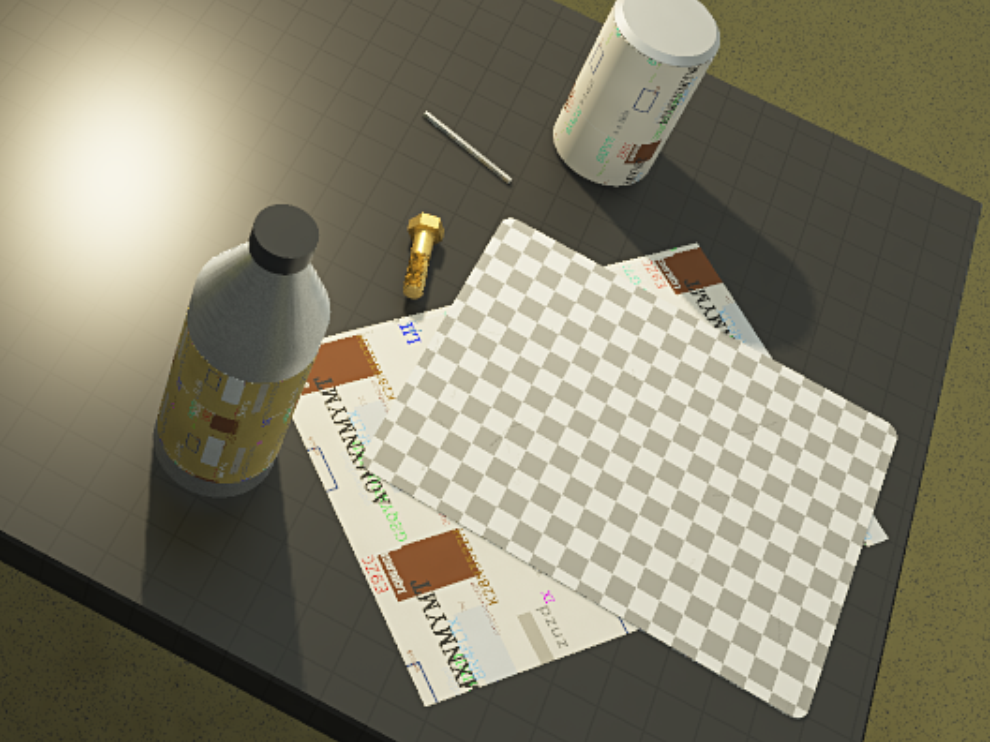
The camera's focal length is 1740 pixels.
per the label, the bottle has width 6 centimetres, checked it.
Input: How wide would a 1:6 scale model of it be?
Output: 1 centimetre
